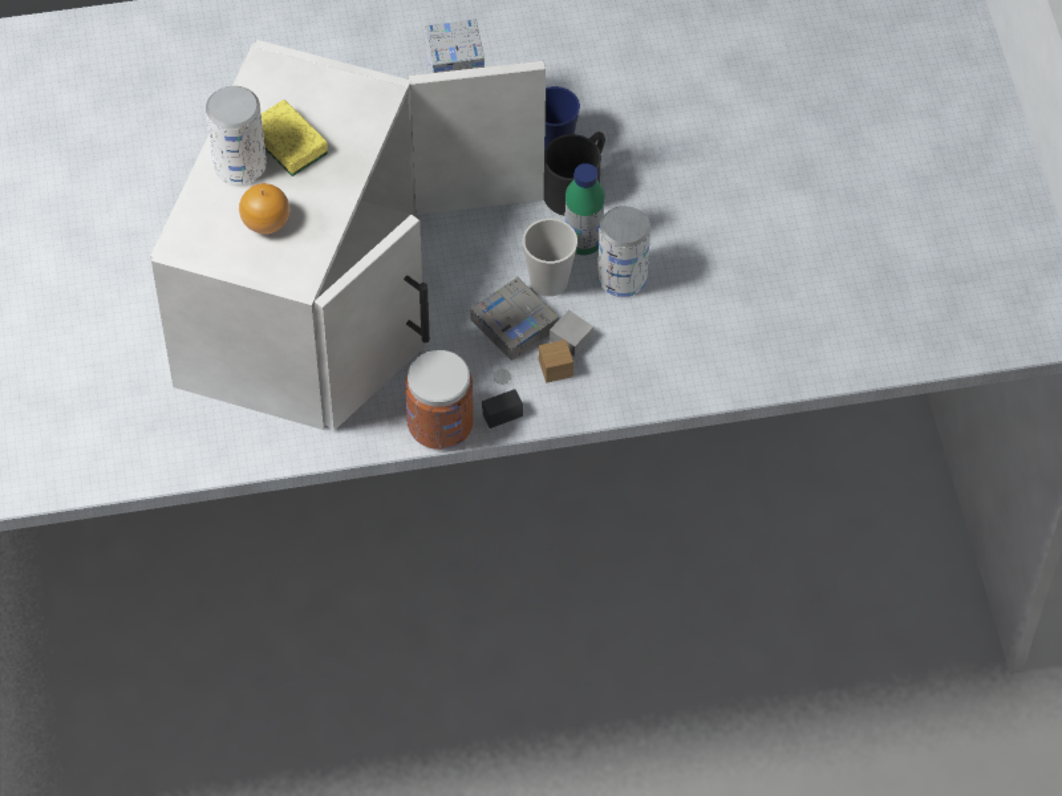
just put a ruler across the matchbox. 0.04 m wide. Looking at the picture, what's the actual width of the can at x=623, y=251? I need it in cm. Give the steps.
Distance from the camera ≈ 389.9 cm
Edge pixels: (600, 250), (649, 252)
Apparent span = √((649 - 600)² + (252 - 250)²) = 49 px
Focal length ≈ 3000 px
Actual span = distance from the camera × apparent span / focal length = 389.9 × 49 / 3000 = 6.4 cm
